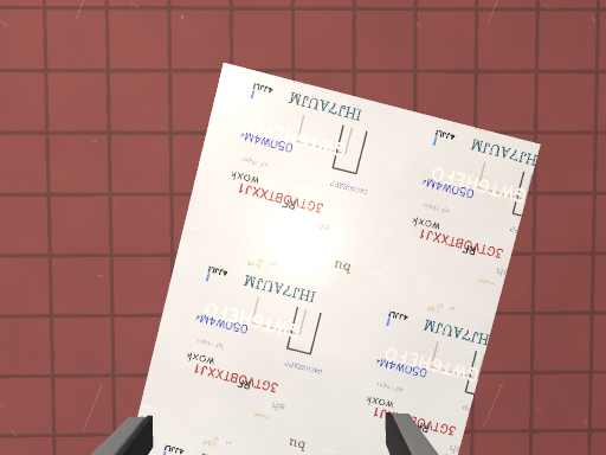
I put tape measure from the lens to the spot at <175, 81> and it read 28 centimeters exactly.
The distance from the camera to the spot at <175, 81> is 28 centimeters.
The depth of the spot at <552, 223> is 29 centimeters.
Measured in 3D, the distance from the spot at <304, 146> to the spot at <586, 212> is 19 centimeters.
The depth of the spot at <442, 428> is 29 centimeters.
